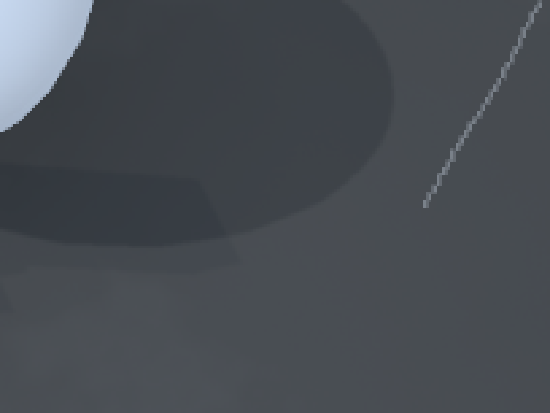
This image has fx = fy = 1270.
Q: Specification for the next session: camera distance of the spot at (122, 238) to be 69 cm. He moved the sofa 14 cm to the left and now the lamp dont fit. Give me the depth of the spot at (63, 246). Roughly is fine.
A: Approximately 19 cm.
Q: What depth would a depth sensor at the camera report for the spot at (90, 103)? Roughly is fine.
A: I'd estimate 20 cm.
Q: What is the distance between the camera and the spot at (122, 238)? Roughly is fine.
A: Roughly 19 cm from the viewpoint.
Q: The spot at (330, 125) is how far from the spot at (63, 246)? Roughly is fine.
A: Approximately 5 cm.
